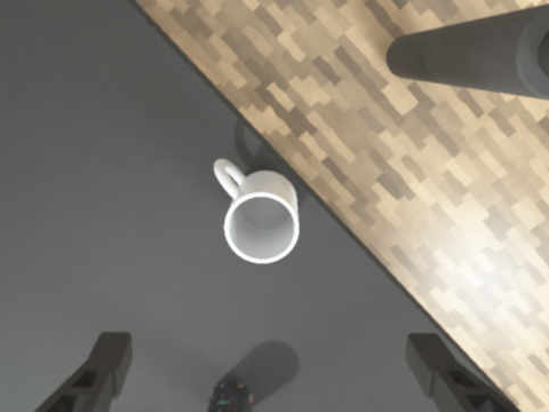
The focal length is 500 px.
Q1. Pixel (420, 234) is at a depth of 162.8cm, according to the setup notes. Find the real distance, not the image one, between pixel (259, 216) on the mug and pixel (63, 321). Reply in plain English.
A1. Pixel (259, 216) on the mug and pixel (63, 321) are 37.4cm apart.

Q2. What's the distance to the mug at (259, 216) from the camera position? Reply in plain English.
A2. The depth of the mug at (259, 216) is 73.6cm.

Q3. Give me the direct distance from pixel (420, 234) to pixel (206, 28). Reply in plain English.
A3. Pixel (420, 234) and pixel (206, 28) are 92.6cm apart.

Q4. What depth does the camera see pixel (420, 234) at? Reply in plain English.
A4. The depth of pixel (420, 234) is 162.8cm.

